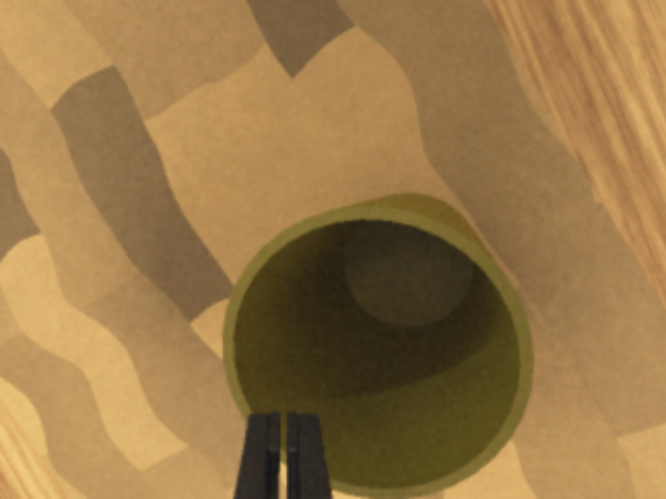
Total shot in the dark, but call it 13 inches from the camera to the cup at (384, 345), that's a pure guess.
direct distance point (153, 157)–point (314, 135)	2.5 inches
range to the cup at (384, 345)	10 inches
